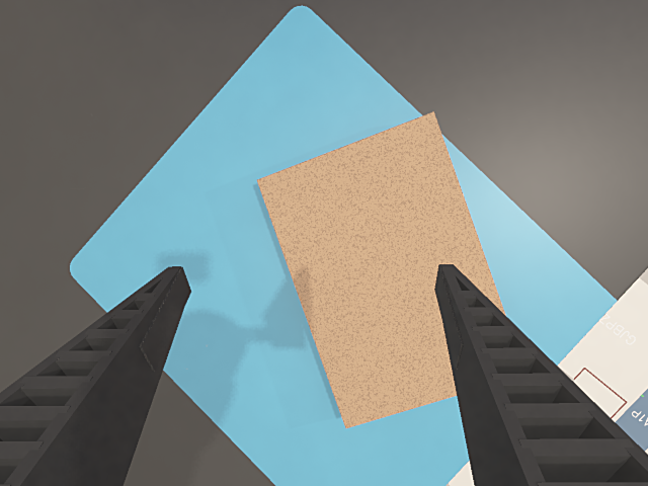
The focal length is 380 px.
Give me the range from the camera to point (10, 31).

That's 15.6 inches.

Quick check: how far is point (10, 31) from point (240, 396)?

16.5 inches or so.

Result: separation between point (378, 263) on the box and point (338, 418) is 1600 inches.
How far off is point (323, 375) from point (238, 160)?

Approximately 8.5 inches.

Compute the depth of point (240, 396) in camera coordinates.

About 14.7 inches from the camera.

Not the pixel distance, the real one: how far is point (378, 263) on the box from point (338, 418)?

About 6.1 inches, going by the photo. Is 1600 inches a typo?

